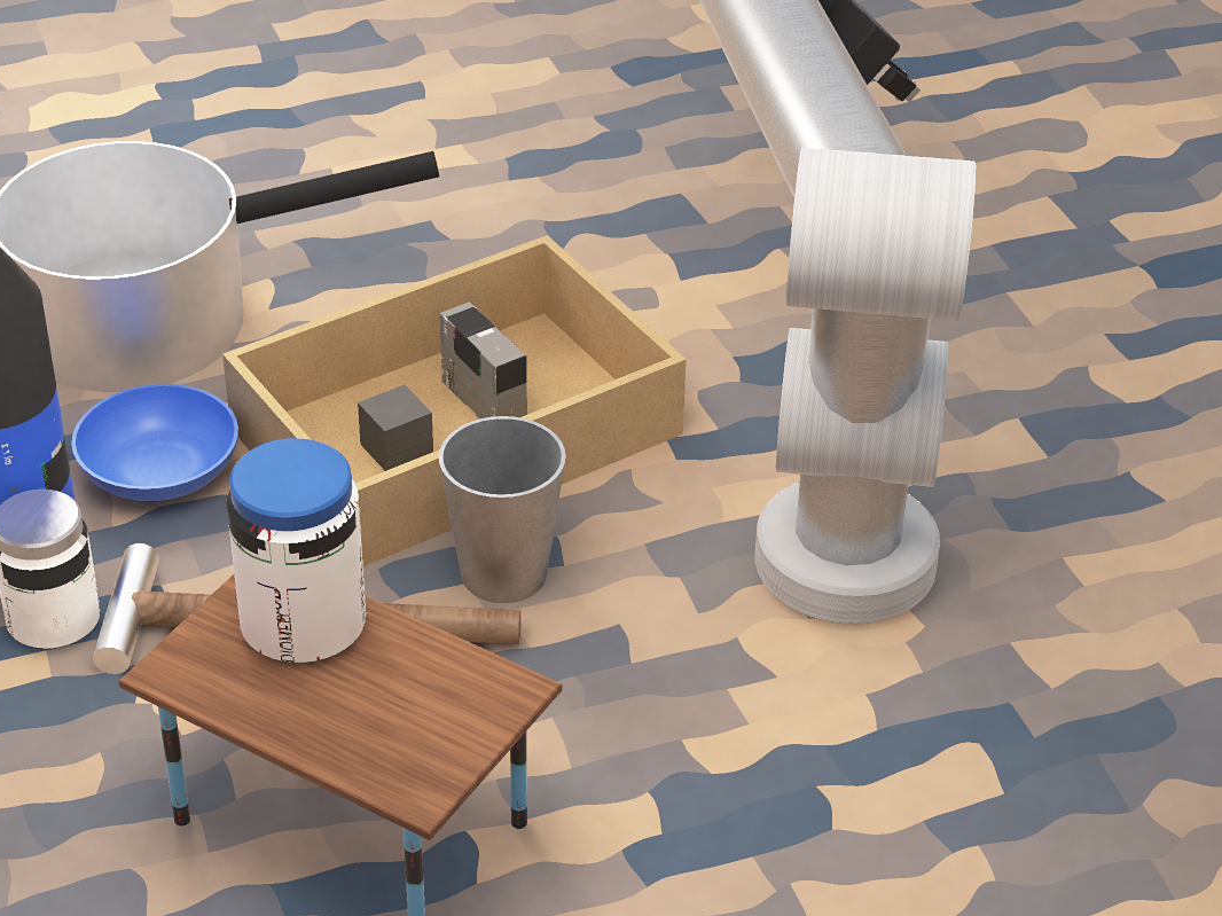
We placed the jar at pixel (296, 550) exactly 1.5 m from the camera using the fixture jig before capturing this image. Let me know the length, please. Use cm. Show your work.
Depth ≈ 150.0 cm, as given
Edge pixels: (288, 439), (303, 661)
Size in pixels = √((303 - 288)² + (661 - 439)²) = 223 px
Focal length ≈ 2460 px
True size = depth × size in pixels / focal length = 150.0 × 223 / 2460 = 13.6 cm
